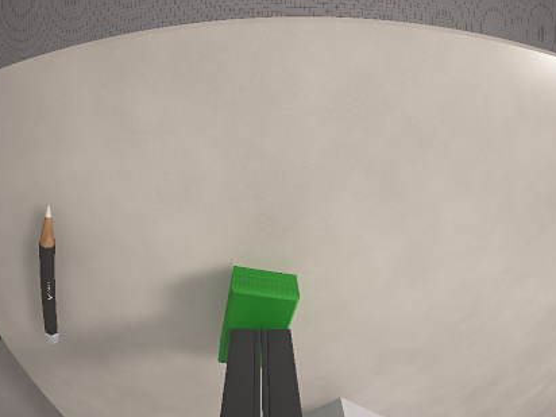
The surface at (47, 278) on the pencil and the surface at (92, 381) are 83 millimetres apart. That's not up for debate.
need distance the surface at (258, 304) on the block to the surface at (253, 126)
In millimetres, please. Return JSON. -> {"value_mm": 55}
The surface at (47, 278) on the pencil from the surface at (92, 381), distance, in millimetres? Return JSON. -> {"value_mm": 83}
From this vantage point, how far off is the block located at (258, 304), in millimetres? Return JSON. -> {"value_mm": 100}
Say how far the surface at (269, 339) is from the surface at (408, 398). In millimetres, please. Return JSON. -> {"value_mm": 130}
